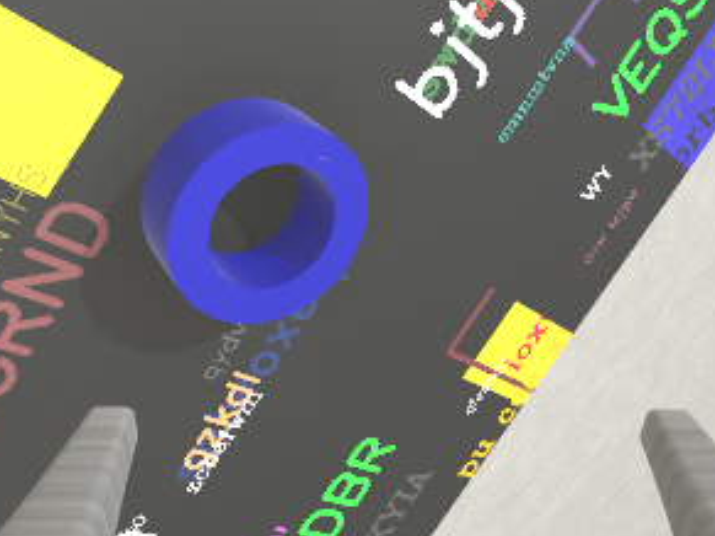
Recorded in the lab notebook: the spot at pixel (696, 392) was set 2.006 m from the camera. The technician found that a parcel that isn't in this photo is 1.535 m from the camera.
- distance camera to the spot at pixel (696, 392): 2.006 m.
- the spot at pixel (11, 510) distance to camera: 0.215 m.
